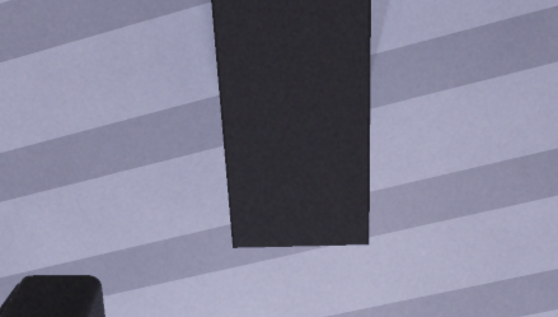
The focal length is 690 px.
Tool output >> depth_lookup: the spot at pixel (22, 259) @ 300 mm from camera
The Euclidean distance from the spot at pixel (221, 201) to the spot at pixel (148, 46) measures 71 mm.
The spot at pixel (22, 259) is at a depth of 300 mm.
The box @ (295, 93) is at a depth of 190 mm.
